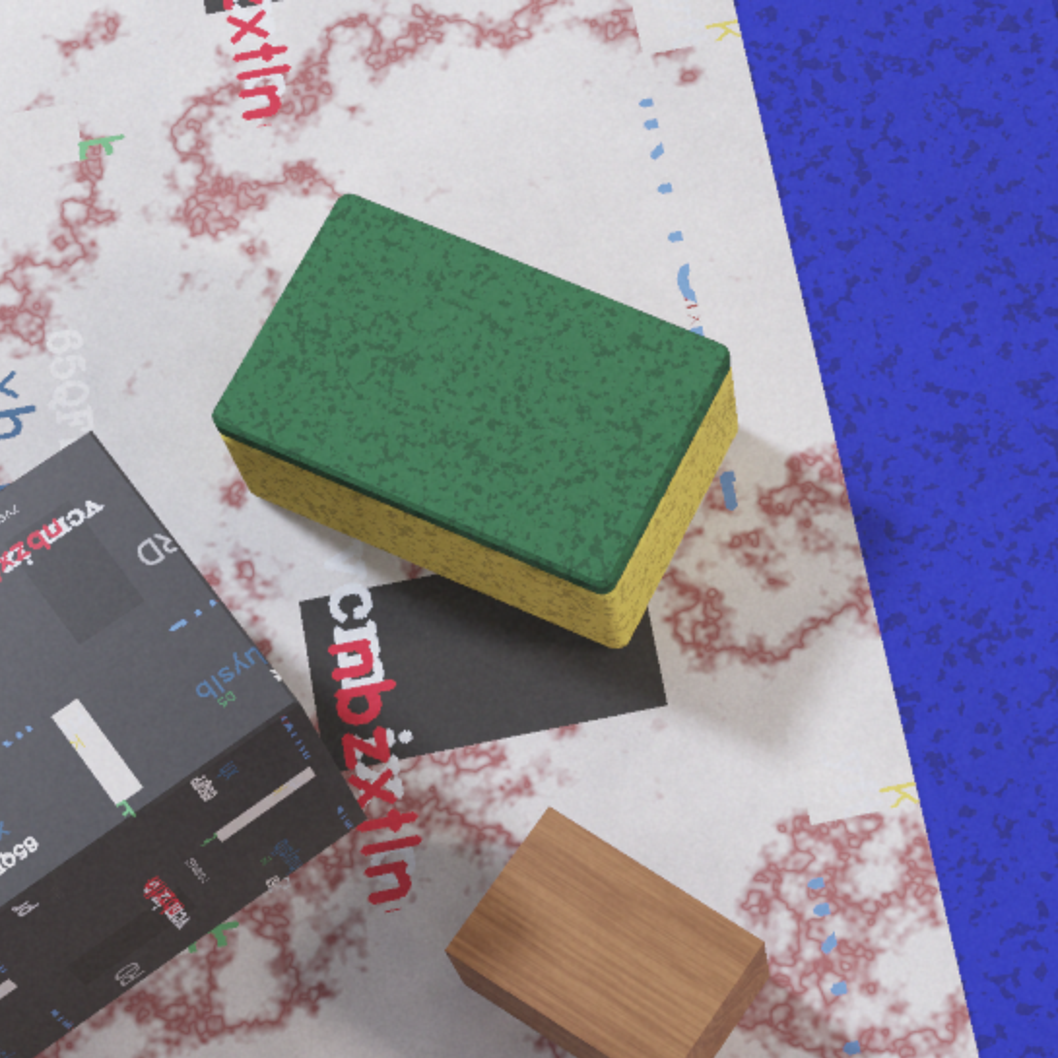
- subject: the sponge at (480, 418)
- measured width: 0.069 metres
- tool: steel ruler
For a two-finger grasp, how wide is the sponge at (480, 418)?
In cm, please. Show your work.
Actual size ≈ 6.9 cm (your figure)
There's nothing to calculate: the width is 6.9 cm.
